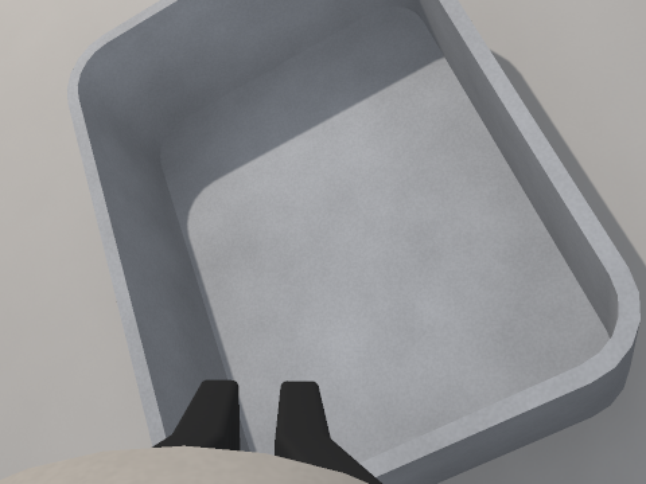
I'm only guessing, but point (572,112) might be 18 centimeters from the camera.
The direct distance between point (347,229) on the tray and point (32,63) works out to 16 centimeters.
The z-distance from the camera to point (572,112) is 21 centimeters.
